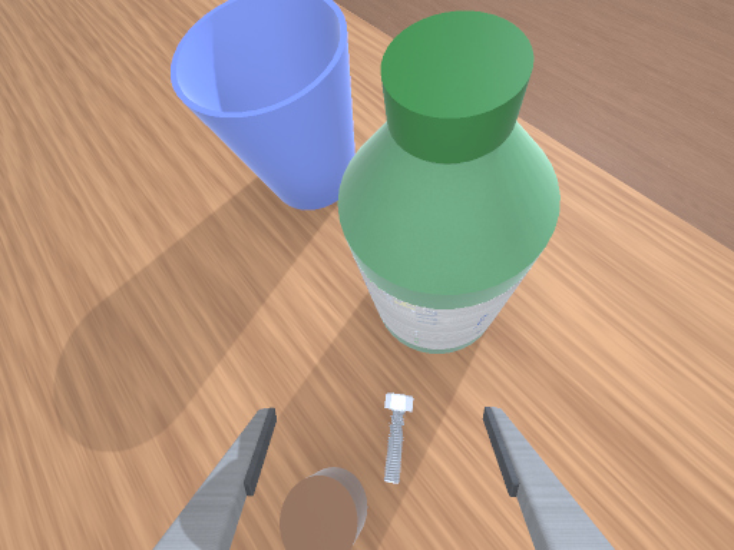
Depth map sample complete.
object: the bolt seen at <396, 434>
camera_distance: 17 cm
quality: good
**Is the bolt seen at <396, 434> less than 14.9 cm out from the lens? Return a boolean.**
false

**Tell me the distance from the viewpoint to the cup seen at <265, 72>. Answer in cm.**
20.7

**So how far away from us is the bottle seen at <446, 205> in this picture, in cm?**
8.3

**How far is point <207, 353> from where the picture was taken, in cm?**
20.9

